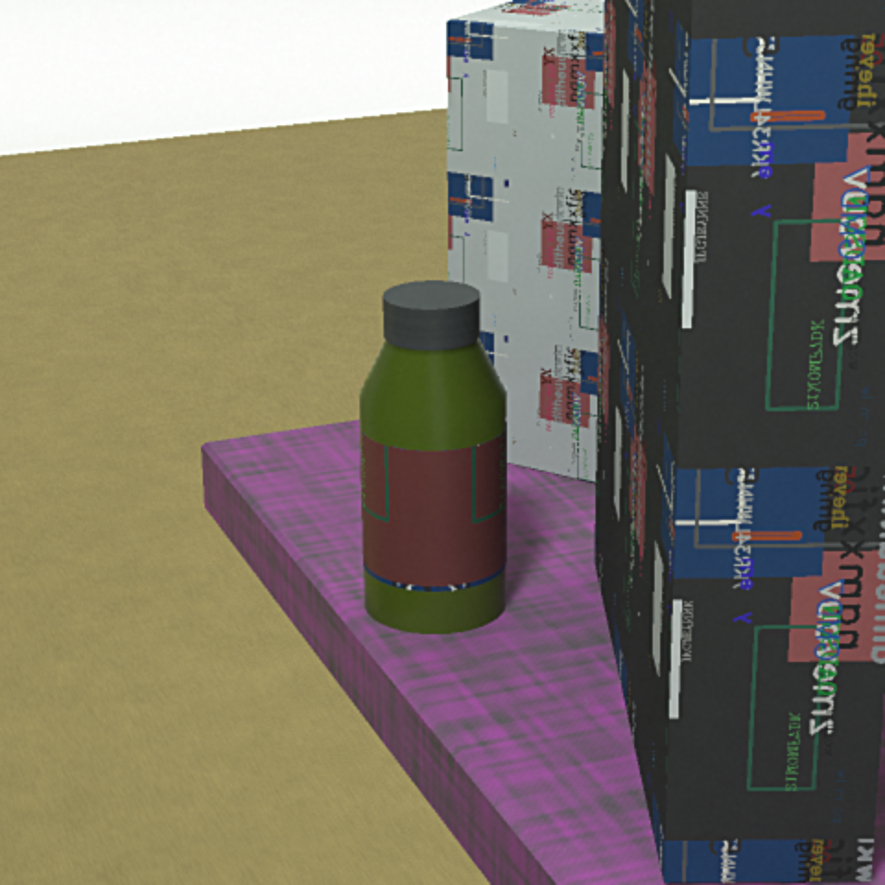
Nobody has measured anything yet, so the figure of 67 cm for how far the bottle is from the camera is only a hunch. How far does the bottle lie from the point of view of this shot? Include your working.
Actual span ≈ 11.1 cm
Edges: (433, 281), (433, 633)
Apparent span = 633 - 281 = 352 px
Focal length ≈ 2130 px
Distance = focal length * actual span / apparent span = 2130 * 11.1 / 352 = 67.2 cm
